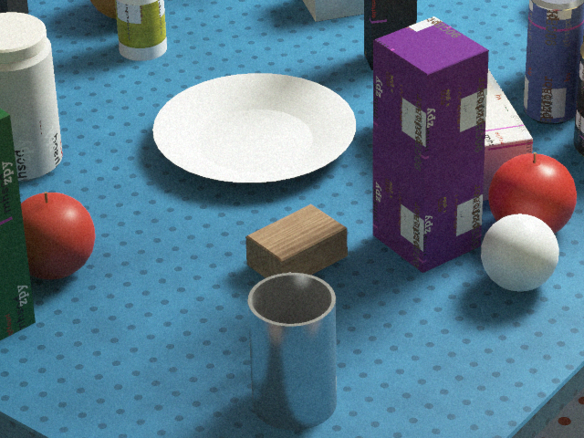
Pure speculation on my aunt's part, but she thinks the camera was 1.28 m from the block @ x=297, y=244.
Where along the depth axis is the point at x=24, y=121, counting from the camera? 1.82 m.
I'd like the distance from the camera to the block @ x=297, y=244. 1.72 m.
